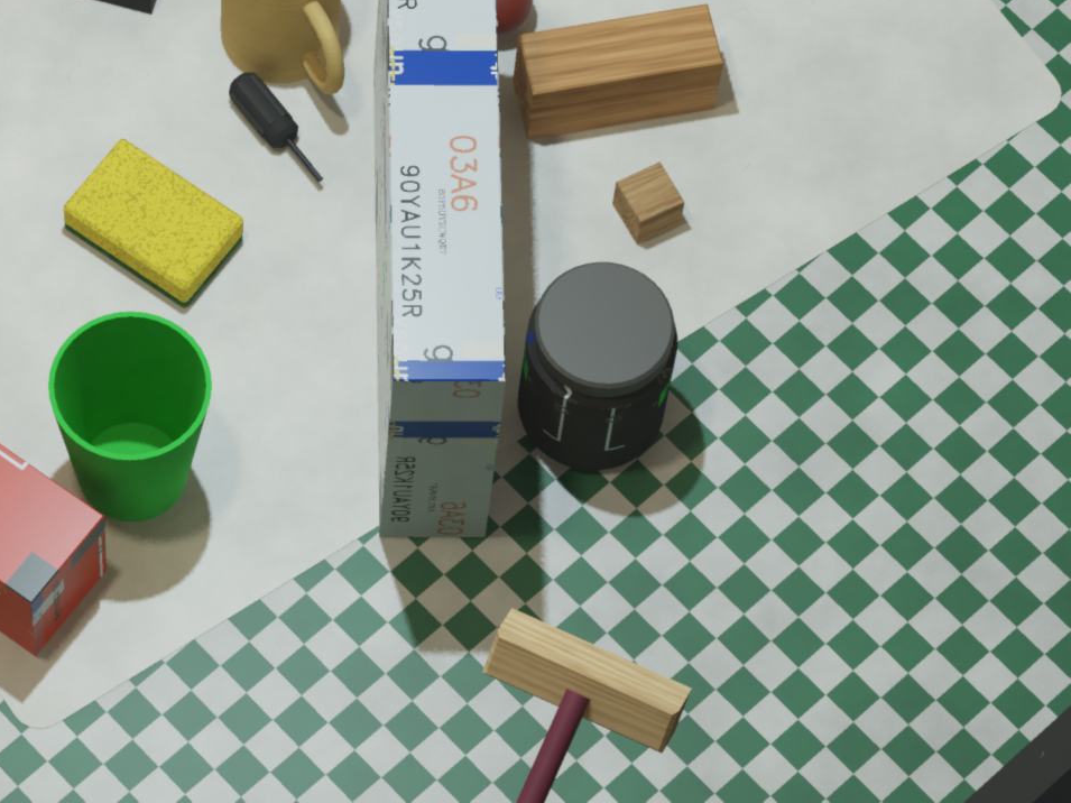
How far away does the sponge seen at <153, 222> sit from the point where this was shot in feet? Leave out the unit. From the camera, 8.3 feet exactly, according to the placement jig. 8.3
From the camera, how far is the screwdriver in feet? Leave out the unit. 8.4
